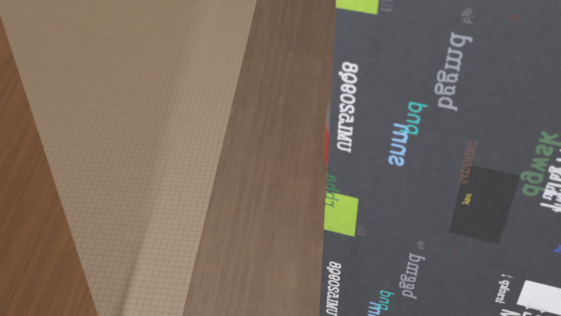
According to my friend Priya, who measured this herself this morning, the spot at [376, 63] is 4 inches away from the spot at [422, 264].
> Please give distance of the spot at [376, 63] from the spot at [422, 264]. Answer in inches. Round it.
4
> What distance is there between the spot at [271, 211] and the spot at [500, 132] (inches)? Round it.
12
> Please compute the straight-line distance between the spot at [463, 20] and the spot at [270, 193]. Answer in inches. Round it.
13
